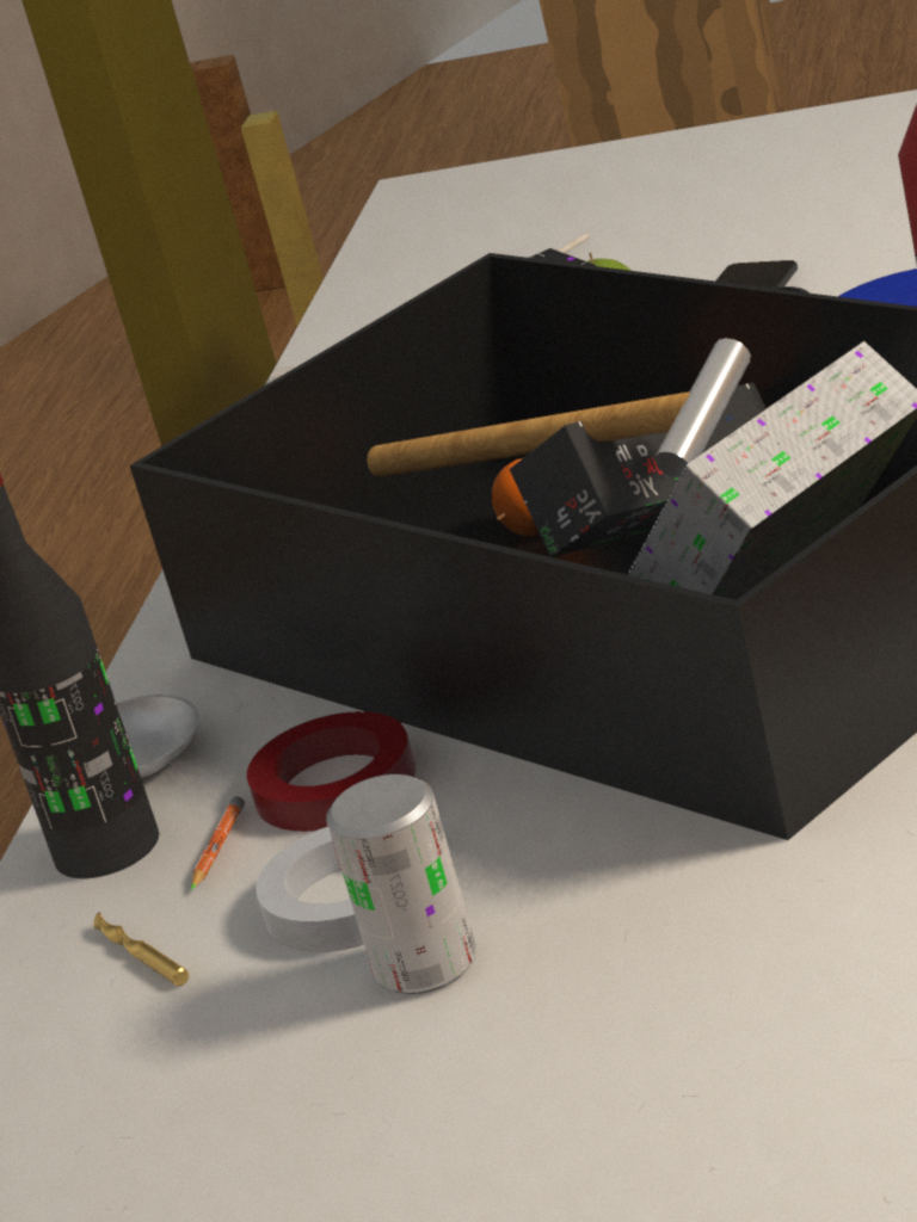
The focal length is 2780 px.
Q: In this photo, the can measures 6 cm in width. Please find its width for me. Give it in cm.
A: 6
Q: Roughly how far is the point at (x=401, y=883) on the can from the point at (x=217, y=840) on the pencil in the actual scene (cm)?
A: 26
